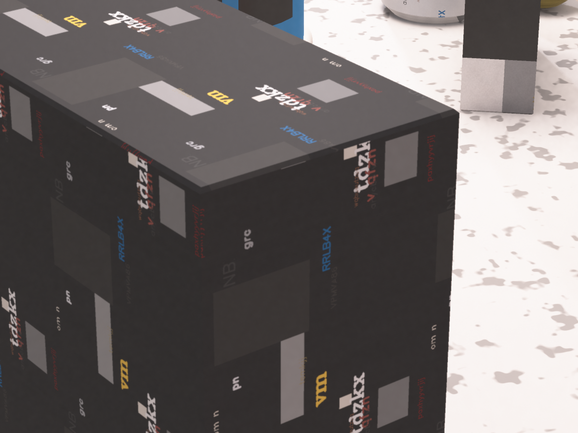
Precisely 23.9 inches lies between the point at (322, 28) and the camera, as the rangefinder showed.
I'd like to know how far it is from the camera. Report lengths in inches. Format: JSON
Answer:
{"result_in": 23.9}
